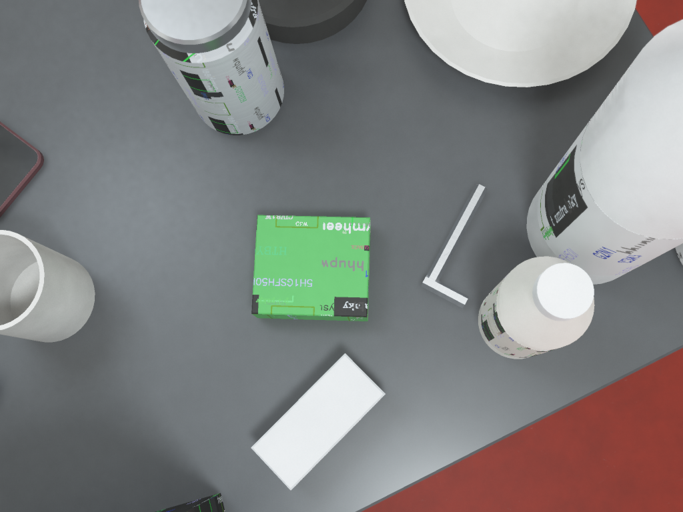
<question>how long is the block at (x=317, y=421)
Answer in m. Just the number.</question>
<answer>0.09</answer>
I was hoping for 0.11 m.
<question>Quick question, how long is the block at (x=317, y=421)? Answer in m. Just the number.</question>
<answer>0.09</answer>
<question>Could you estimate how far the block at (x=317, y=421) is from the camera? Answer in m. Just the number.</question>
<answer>0.51</answer>
